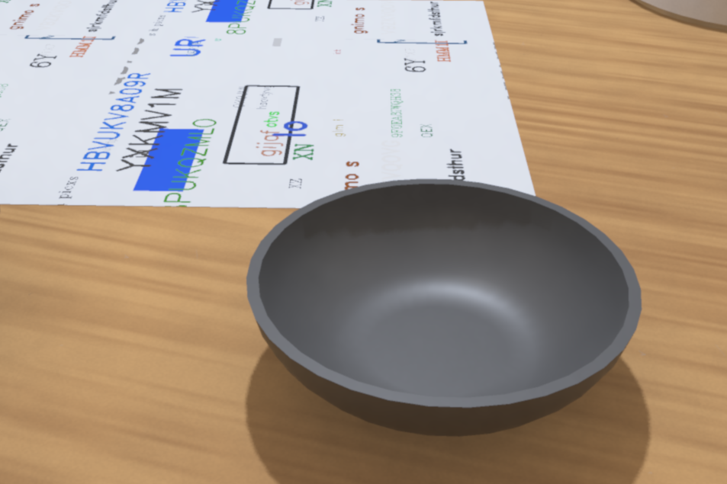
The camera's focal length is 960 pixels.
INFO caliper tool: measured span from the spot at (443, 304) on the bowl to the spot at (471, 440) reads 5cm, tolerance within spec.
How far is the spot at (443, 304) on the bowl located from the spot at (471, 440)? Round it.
5cm.
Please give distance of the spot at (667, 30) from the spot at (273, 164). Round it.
23cm.
